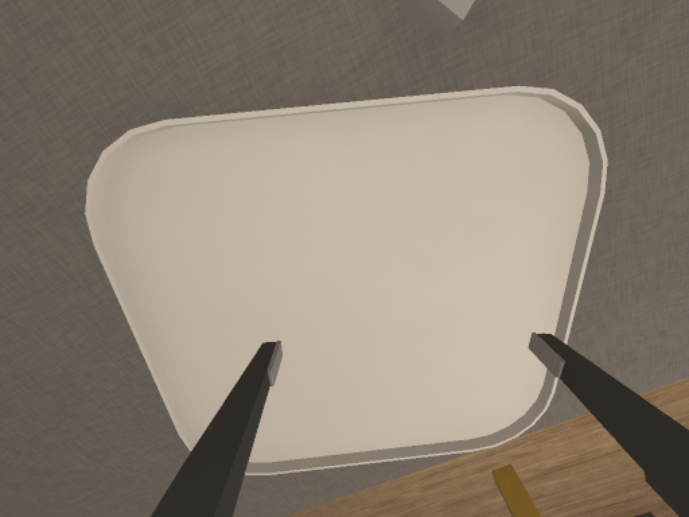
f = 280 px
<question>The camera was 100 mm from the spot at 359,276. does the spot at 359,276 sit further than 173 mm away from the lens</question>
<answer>Nope</answer>
